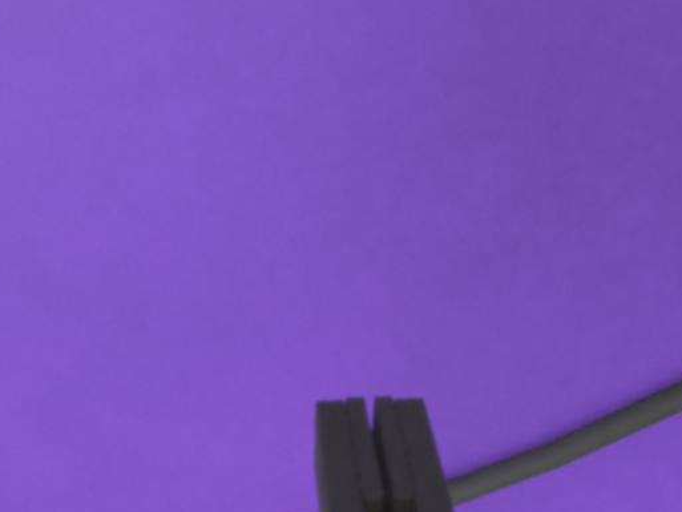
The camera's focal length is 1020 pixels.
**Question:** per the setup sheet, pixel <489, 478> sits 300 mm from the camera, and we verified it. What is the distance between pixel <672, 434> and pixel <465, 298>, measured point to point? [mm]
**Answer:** 82 mm

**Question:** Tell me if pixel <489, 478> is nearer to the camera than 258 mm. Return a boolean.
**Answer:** false

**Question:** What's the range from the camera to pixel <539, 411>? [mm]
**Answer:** 298 mm

